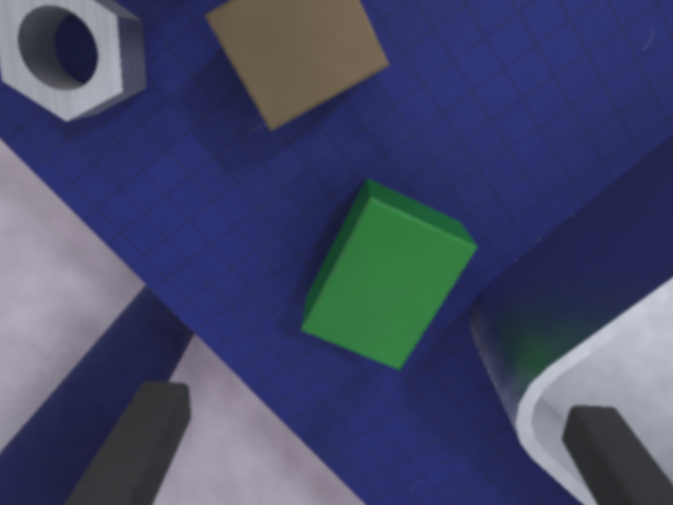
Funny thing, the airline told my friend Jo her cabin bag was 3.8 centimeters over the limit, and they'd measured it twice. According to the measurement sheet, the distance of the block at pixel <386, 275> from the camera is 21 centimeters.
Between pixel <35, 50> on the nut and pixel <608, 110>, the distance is 25 centimeters.
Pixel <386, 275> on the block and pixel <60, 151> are 16.5 centimeters apart.
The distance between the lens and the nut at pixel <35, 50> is 19.7 centimeters.
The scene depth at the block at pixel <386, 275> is 21 centimeters.
